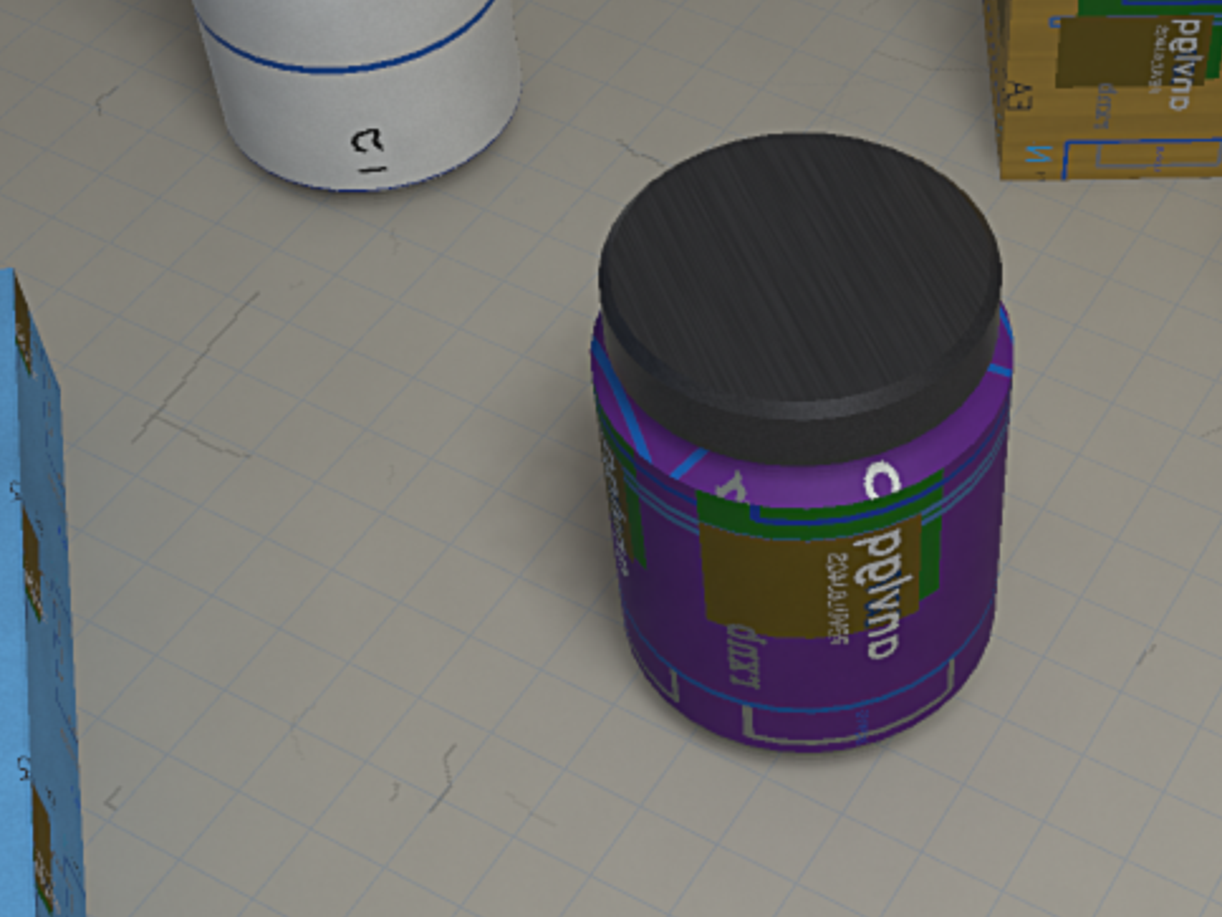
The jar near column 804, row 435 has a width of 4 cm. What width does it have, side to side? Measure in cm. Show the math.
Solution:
Actual size = 4.0 cm (from the question)
So the width is 4.0 cm.
